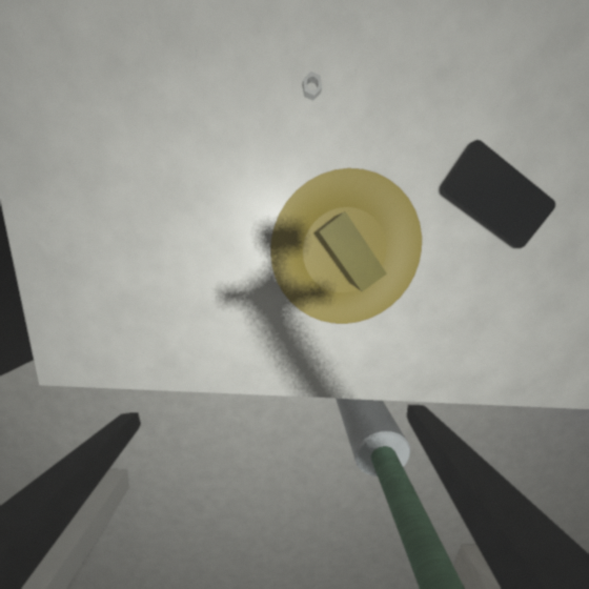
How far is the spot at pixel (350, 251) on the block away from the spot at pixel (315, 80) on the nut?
0.19 metres.
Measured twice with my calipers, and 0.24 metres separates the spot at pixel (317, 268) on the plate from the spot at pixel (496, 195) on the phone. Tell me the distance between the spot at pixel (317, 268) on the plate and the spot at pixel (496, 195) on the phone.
0.24 metres.
